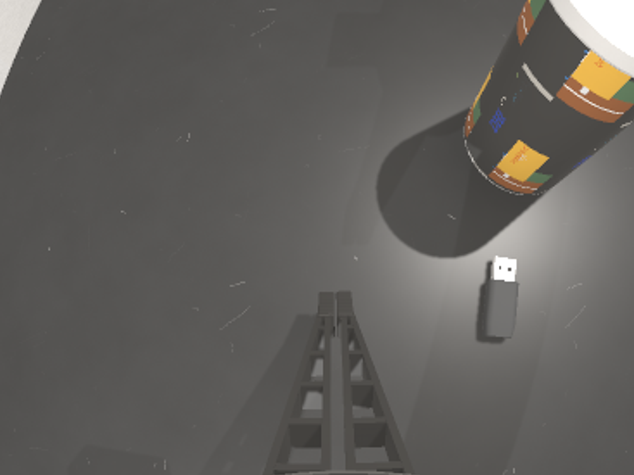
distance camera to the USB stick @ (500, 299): 19.4 centimeters
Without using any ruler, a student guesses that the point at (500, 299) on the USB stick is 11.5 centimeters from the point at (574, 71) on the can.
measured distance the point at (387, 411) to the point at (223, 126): 18.1 centimeters
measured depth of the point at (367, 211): 21.8 centimeters
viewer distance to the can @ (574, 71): 11.8 centimeters
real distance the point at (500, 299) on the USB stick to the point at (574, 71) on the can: 11.6 centimeters
